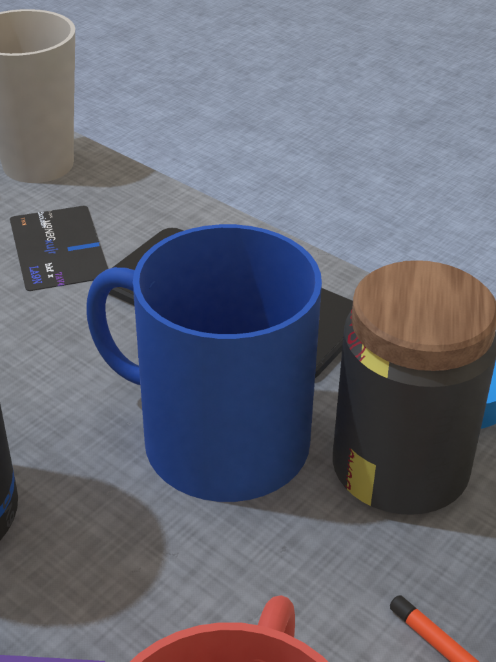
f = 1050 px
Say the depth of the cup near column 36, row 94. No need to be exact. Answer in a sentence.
The depth at the cup near column 36, row 94 is 70 cm.

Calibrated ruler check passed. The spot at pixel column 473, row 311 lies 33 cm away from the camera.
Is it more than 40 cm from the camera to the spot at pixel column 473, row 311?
Nope

